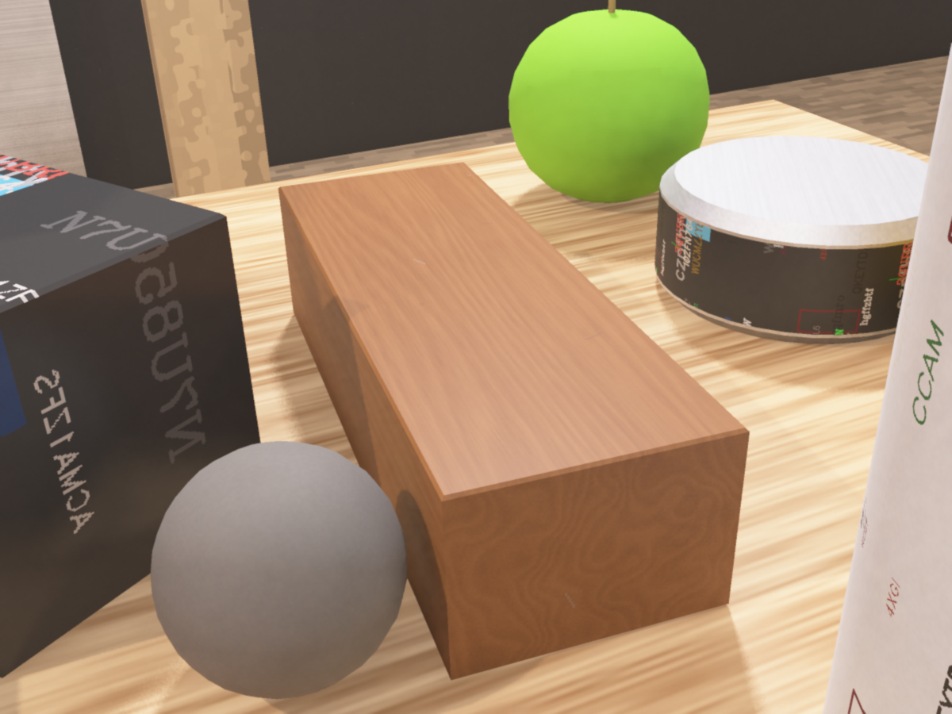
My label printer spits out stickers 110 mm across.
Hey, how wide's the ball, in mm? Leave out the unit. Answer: 41
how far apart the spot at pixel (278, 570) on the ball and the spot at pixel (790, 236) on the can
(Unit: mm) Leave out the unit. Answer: 171
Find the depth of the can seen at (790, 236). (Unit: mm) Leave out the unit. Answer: 270
